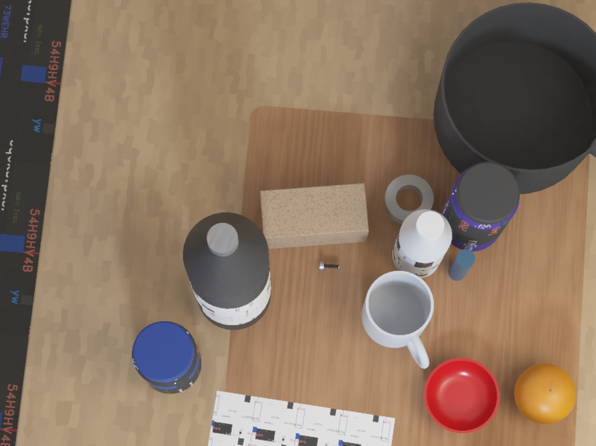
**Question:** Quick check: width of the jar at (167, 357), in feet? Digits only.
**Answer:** 0.2

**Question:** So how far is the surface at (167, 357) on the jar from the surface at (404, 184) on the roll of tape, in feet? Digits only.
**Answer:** 1.2

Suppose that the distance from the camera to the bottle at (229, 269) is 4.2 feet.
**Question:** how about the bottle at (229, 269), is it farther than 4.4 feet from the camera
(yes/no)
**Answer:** no

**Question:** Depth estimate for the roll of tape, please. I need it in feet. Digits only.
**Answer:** 5

